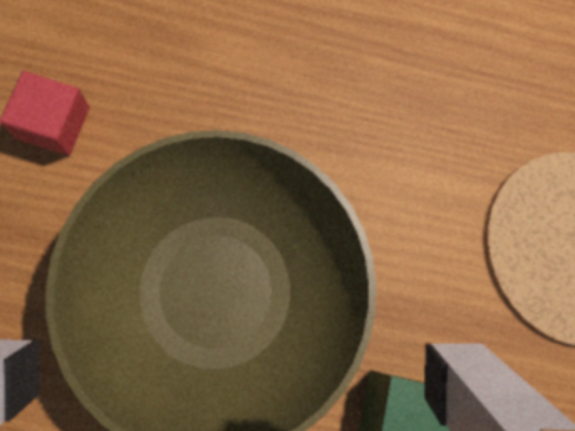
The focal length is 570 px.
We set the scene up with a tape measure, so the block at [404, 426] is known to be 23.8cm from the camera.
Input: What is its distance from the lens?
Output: 23.8cm.
